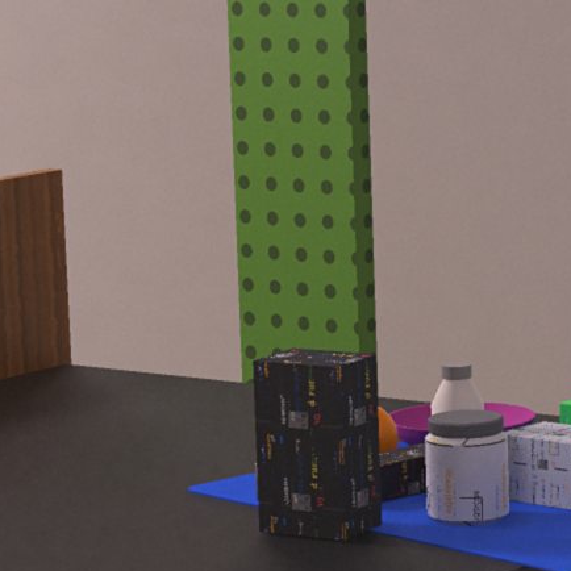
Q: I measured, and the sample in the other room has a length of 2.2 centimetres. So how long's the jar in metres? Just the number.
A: 0.11
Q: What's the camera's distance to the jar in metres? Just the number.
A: 3.26
